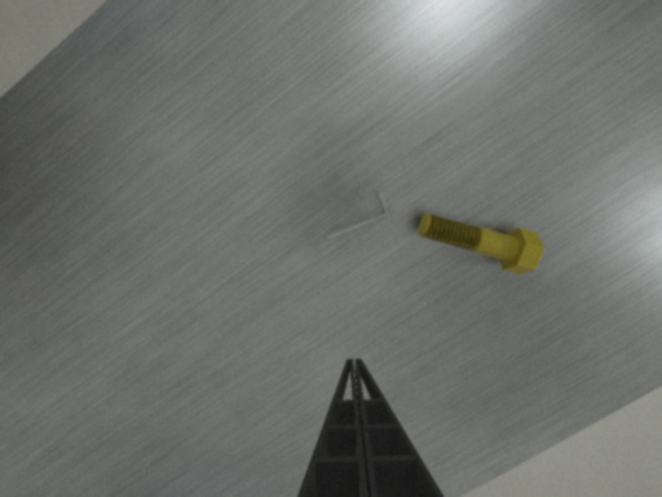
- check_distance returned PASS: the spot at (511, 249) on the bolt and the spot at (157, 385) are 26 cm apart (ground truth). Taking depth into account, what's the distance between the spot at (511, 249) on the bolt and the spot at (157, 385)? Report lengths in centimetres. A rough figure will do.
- 26 cm.
